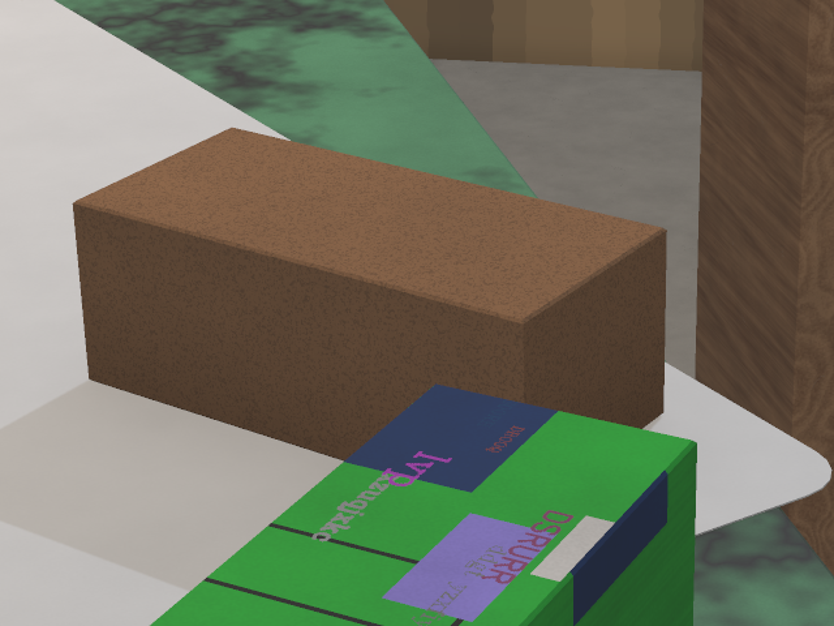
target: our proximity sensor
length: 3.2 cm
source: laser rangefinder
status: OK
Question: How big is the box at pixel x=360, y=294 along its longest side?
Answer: ~17.1 cm

